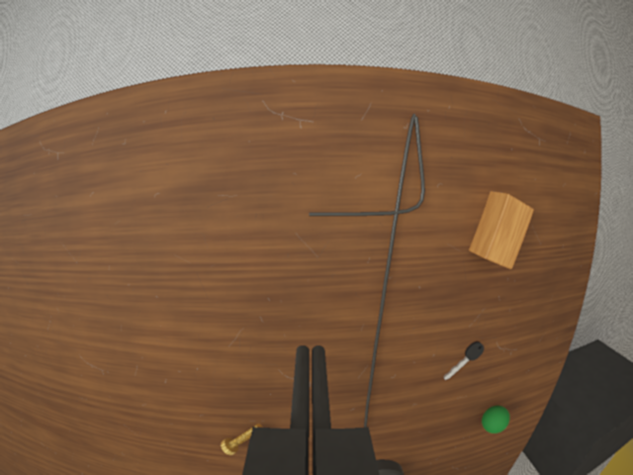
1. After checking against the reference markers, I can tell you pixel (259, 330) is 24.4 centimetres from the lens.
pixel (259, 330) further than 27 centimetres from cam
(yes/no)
no
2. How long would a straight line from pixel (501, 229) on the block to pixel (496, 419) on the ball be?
23.3 centimetres
